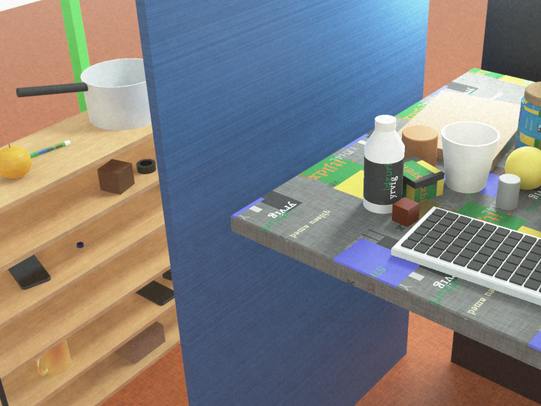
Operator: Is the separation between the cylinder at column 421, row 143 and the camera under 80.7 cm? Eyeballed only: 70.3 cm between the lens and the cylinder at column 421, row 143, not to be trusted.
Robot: no
